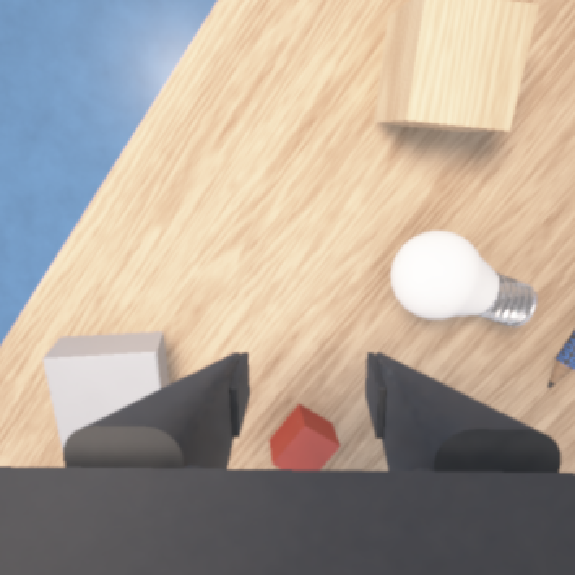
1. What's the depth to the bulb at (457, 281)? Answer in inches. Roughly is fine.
Approx. 9 inches.
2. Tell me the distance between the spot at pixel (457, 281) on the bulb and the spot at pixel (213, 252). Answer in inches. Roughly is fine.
Approx. 5 inches.
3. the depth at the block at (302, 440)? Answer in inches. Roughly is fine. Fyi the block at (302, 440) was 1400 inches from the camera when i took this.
Roughly 11 inches. The 1400 inches figure must have the wrong number or unit.
